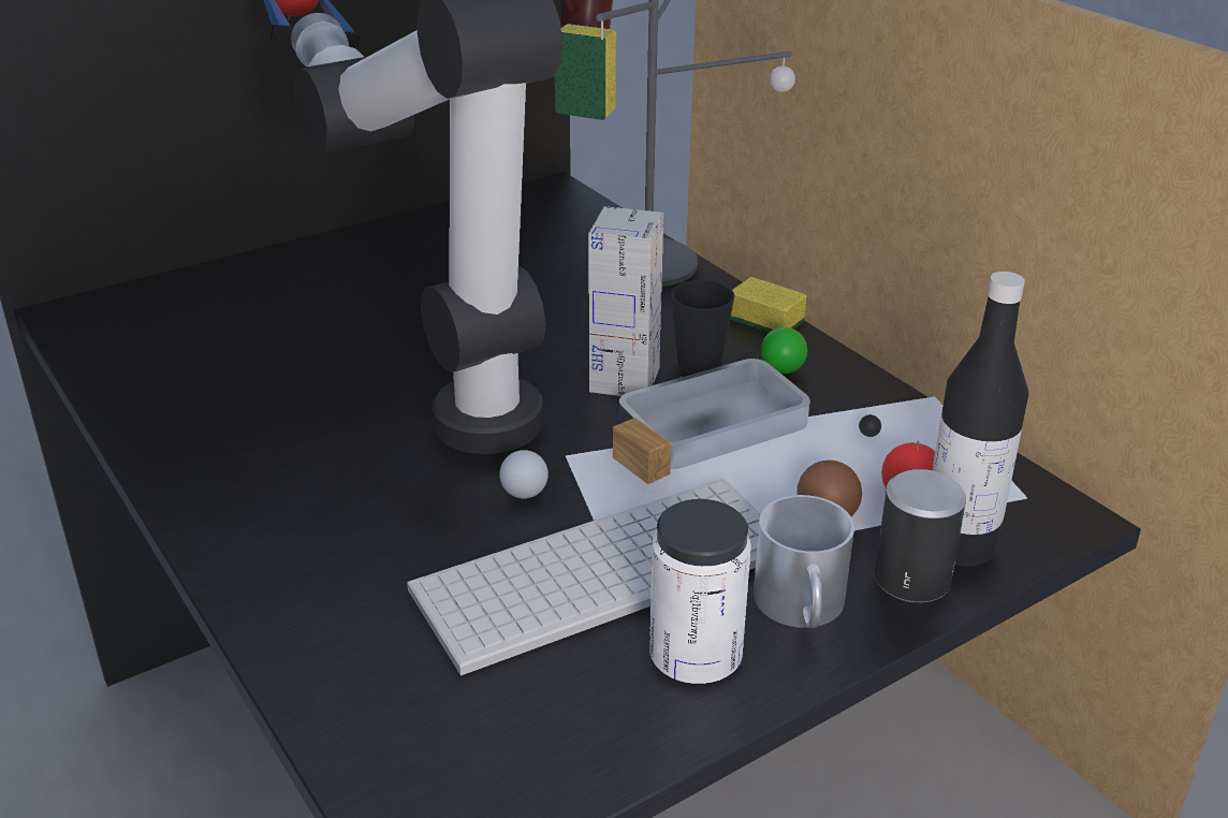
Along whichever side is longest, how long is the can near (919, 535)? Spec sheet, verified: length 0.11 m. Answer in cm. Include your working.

Actual size = 11.0 cm (your figure)
Answer: 11.0 cm
